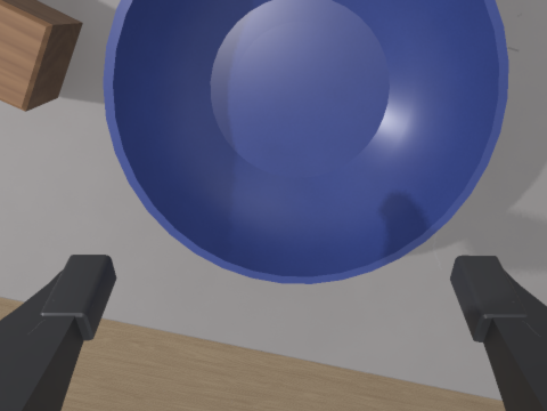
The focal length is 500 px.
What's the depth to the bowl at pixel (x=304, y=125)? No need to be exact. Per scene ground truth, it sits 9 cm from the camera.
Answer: 9 cm
